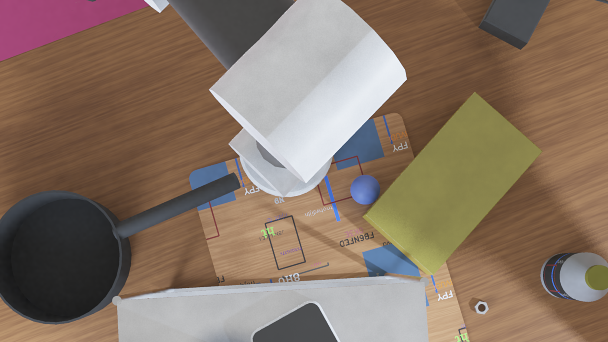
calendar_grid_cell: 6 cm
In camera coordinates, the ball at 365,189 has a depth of 145 cm.
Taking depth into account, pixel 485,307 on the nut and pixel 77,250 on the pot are 56 cm apart.
